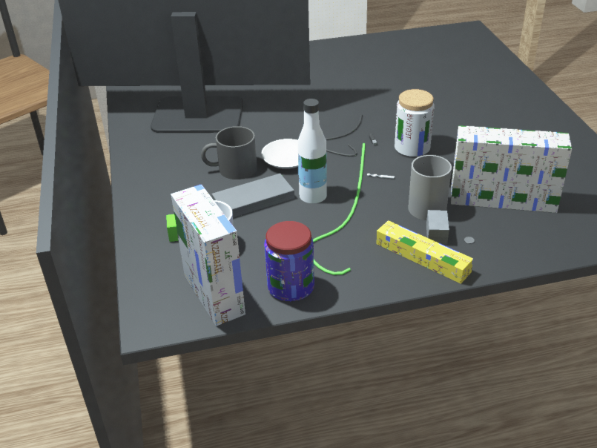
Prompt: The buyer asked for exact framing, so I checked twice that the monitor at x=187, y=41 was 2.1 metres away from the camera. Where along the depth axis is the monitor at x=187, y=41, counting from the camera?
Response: 2.1 metres.

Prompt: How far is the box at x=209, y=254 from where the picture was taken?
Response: 1.47 metres.

